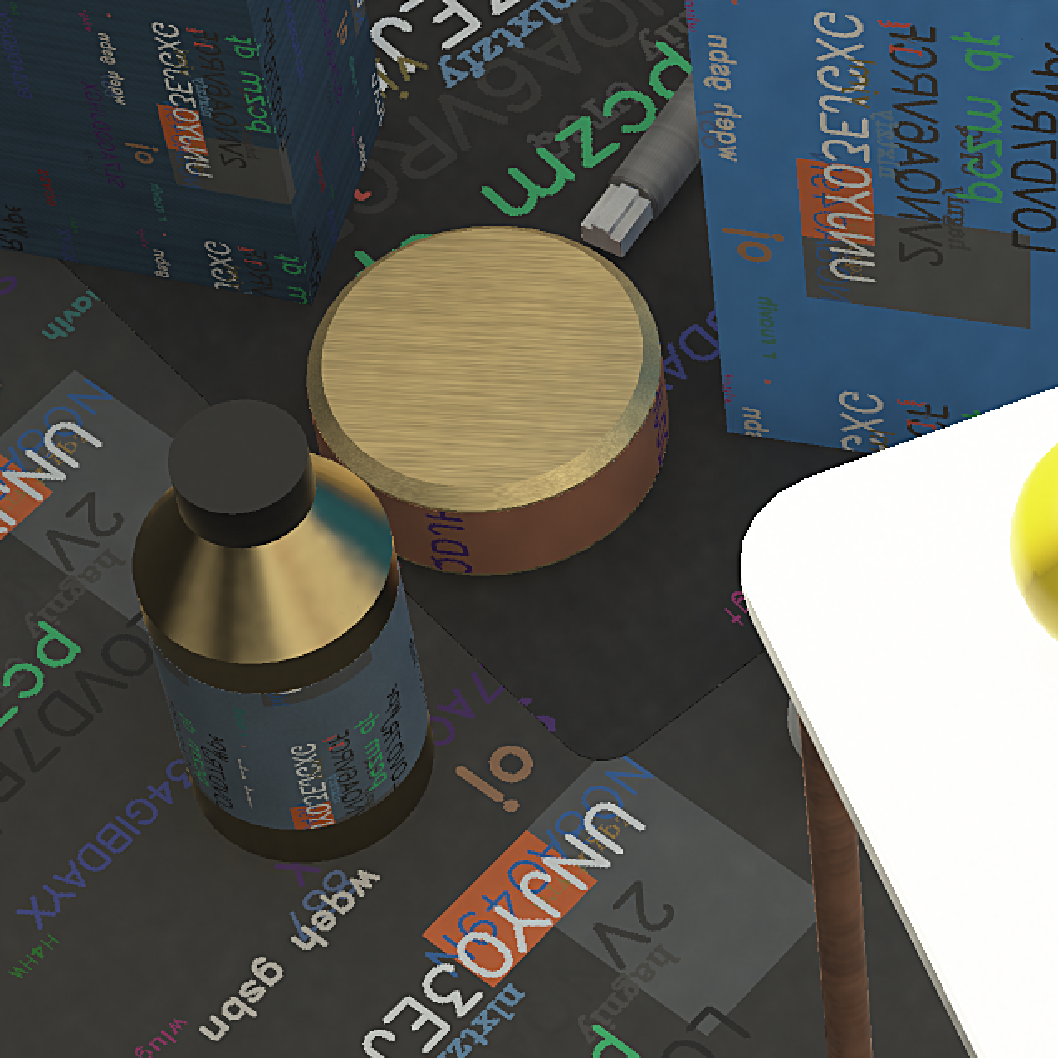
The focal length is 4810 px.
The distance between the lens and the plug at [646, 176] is 1204 millimeters.
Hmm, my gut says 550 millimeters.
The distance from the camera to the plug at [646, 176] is 1204 millimeters.
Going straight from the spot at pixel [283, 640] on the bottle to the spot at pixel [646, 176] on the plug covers 211 millimeters.
